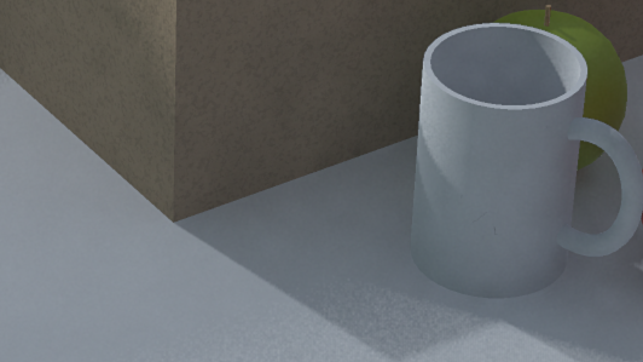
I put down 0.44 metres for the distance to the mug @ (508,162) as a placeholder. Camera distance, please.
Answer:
1.29 metres
